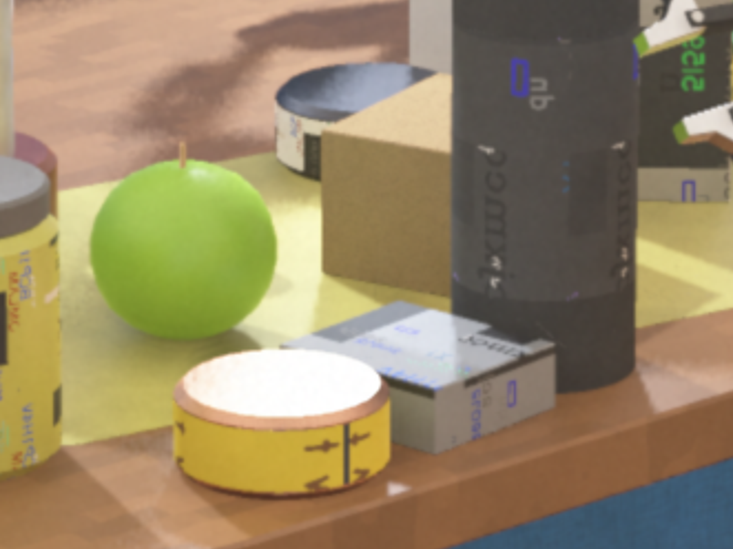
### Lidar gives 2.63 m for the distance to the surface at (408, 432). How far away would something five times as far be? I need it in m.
13.15 m

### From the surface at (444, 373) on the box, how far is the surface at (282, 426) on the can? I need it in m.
0.1 m

